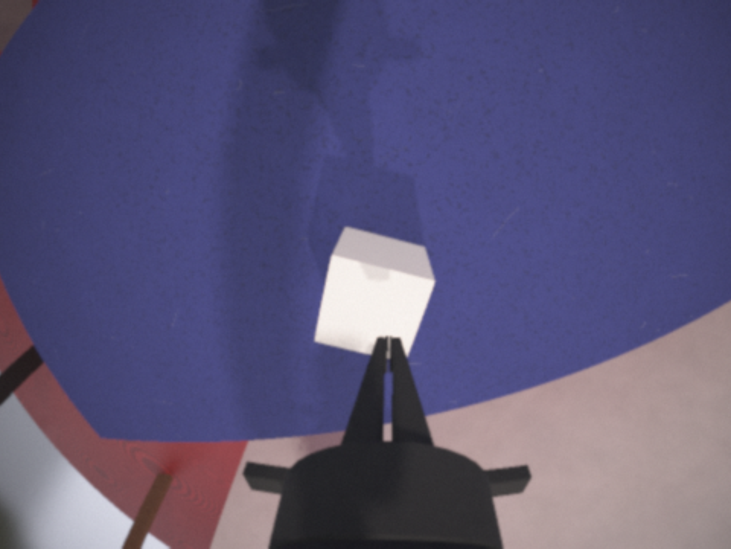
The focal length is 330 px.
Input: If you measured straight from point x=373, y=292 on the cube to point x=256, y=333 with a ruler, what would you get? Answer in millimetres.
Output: ~134 millimeters
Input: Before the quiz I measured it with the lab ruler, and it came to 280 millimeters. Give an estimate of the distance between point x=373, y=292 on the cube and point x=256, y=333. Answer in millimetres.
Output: 280 millimeters
